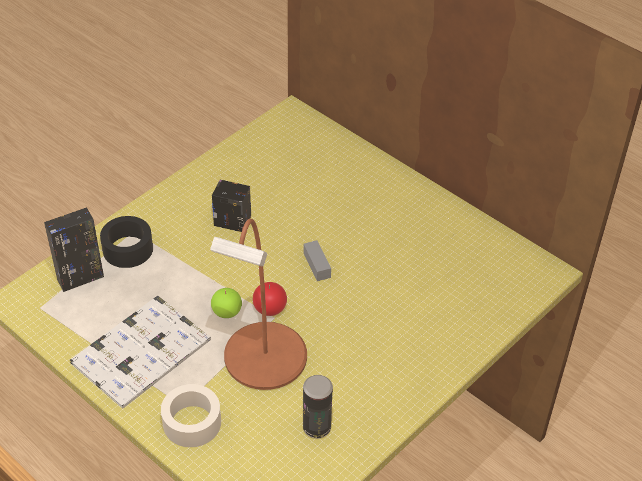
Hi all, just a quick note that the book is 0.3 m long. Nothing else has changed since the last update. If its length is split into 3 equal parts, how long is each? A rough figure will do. 0.1 m
